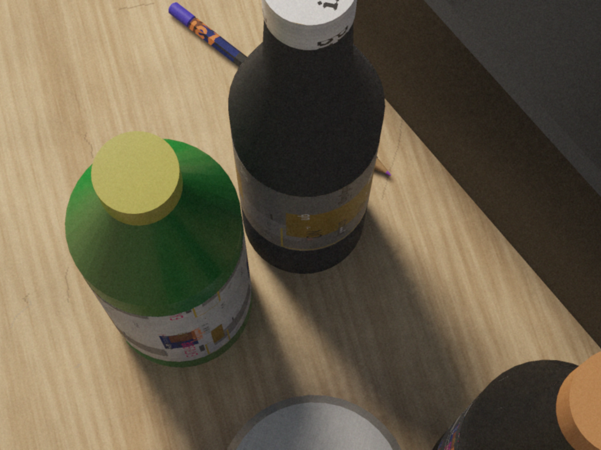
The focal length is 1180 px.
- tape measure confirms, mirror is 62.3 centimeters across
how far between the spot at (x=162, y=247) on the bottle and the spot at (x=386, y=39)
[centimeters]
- Roughly 18 centimeters in a straight line.
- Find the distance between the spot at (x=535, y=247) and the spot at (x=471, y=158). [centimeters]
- About 5.2 centimeters, straight-line.
